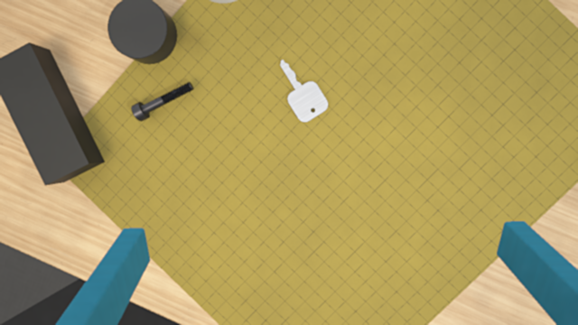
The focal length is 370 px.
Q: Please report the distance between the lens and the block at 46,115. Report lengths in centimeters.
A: About 30.1 centimetres.
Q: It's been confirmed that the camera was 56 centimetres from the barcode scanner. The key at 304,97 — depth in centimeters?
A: Depth: 30.7 centimetres.
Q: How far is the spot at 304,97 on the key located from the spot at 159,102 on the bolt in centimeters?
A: Roughly 12 centimetres in a straight line.
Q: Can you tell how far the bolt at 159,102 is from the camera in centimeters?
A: It's about 30.8 centimetres away.
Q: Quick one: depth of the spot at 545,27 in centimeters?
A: 29.5 centimetres, roughly.
